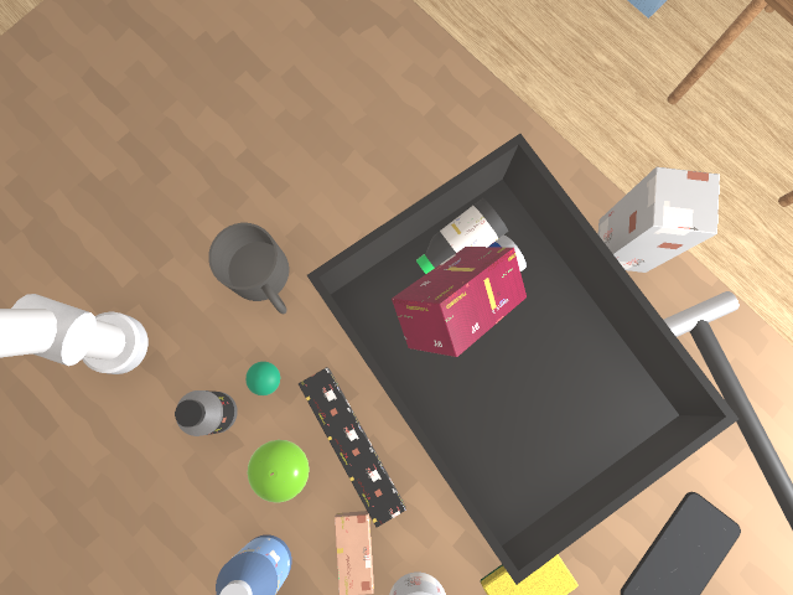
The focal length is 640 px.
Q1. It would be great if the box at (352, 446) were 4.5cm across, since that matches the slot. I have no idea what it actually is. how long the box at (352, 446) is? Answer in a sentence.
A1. The span of the box at (352, 446) along its longest direction is 19.2cm.

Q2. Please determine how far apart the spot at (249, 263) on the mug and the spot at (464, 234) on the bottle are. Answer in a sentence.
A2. From the spot at (249, 263) on the mug to the spot at (464, 234) on the bottle it is 28.7cm.

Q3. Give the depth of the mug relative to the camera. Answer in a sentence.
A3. Seen from the camera, the mug lies at a depth of 84.1cm.

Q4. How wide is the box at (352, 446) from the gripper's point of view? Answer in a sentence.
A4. Edge to edge, the box at (352, 446) spans 4cm.

